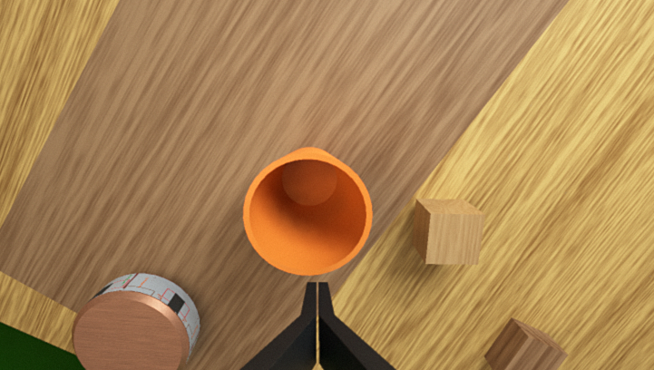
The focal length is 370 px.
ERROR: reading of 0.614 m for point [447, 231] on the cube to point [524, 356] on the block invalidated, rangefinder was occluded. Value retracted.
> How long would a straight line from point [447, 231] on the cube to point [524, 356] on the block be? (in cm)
13 cm
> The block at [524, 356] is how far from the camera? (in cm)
28.6 cm
